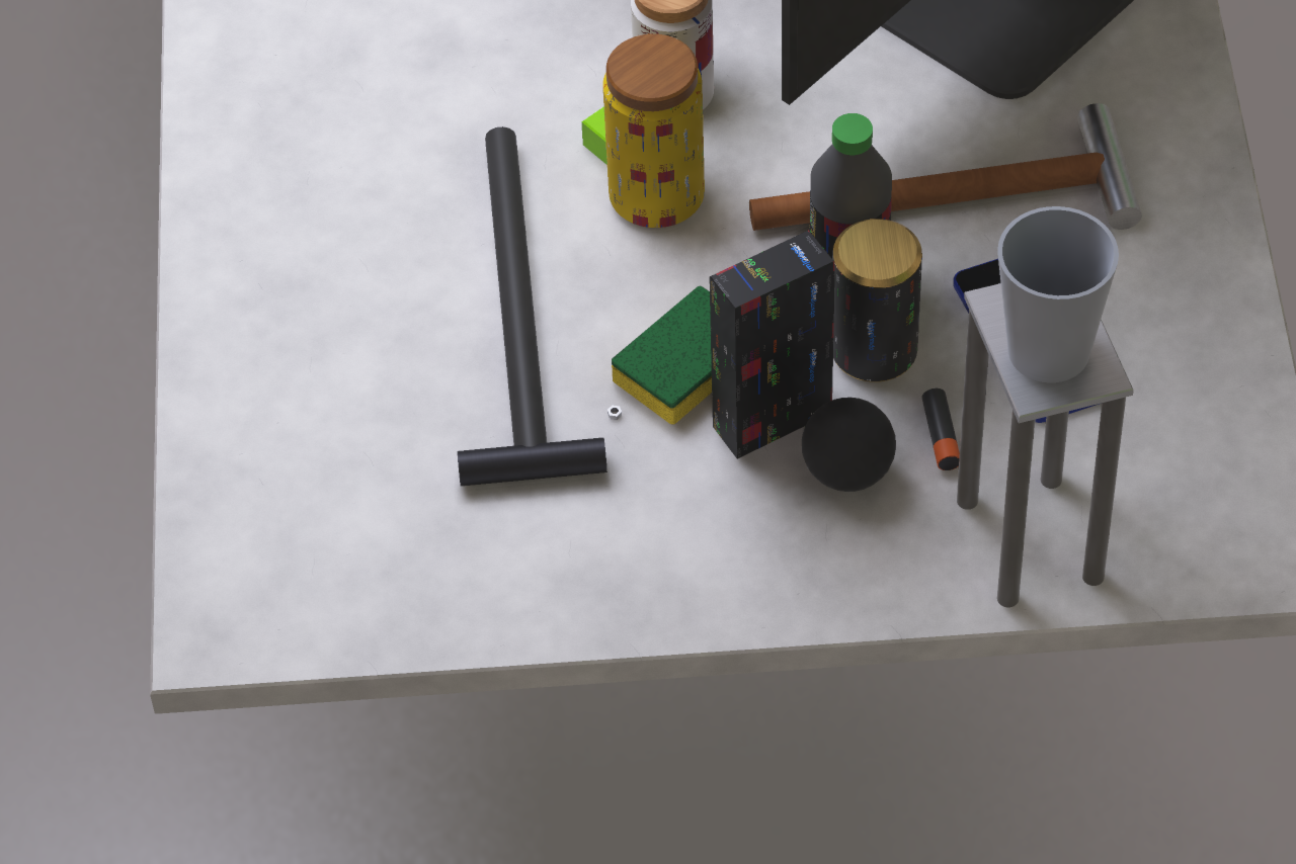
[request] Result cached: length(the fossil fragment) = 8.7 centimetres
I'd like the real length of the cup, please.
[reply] 12 centimetres or so.
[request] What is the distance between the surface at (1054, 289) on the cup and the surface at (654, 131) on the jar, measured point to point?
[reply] About 42 centimetres, straight-line.
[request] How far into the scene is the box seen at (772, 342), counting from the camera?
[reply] Approximately 274 centimetres.
